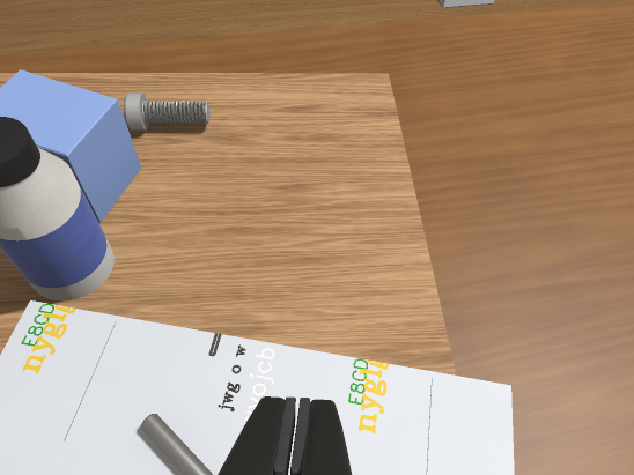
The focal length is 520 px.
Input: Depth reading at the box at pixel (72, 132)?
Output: roughly 11.4 inches
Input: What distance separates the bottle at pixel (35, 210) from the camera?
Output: roughly 9.5 inches
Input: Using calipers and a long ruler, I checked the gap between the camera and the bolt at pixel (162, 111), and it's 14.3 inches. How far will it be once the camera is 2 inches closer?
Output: 12.3 inches
